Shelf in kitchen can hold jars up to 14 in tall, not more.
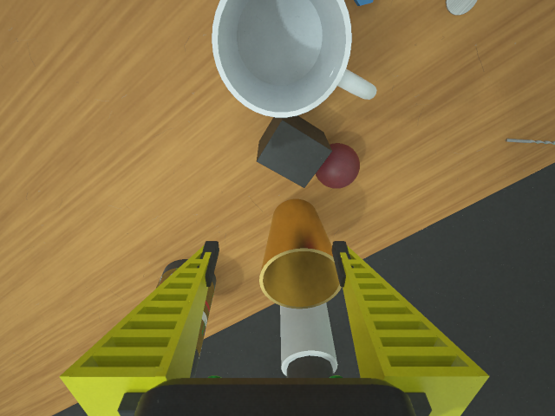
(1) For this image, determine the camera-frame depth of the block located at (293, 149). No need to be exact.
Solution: 9 in
